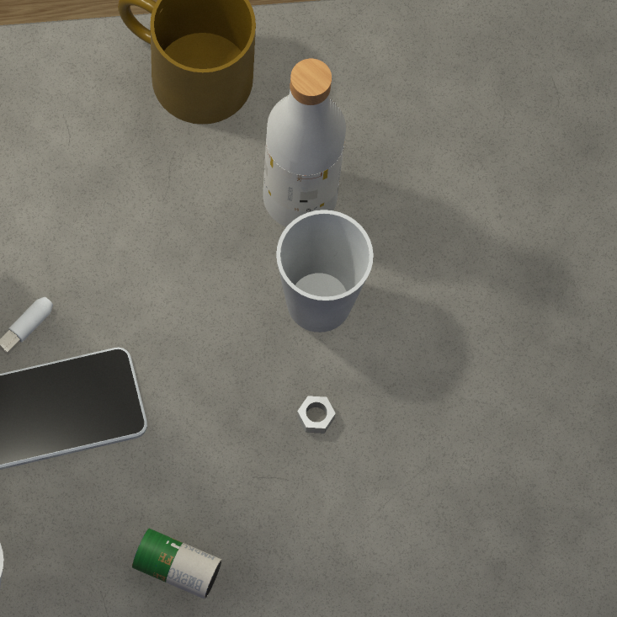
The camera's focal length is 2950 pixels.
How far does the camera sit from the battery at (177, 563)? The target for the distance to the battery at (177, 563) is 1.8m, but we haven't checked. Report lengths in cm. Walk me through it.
True span: about 6.3 cm
Edge pixels: (138, 546), (214, 580)
Apparent span = sqrt((214 - 138)^2 + (580 - 546)^2) = 83 px
Depth = focal length * true span / apparent span = 2950 * 6.3 / 83 = 223.9 cm
